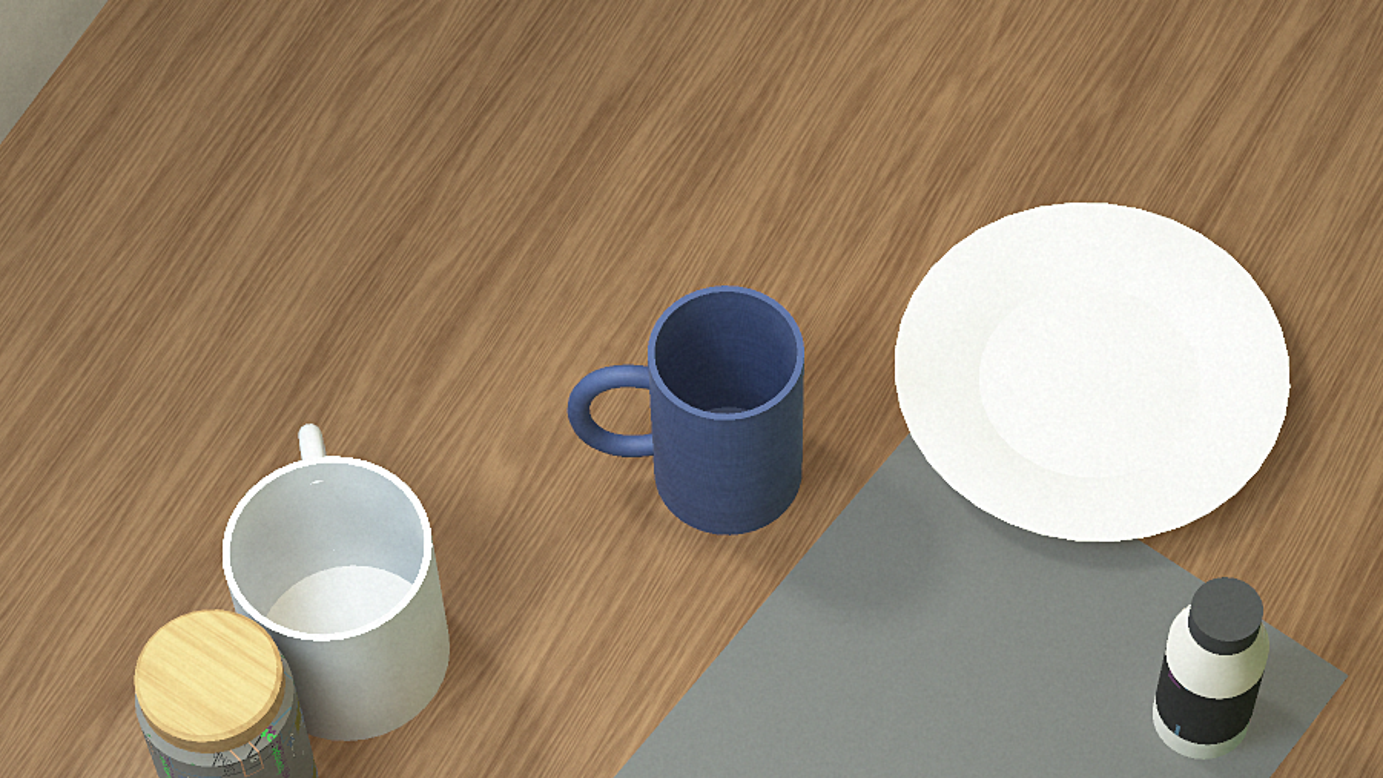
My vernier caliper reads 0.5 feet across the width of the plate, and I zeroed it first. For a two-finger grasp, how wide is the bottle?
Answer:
0.1 feet.
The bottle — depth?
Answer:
4.3 feet.
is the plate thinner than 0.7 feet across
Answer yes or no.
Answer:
Yes.
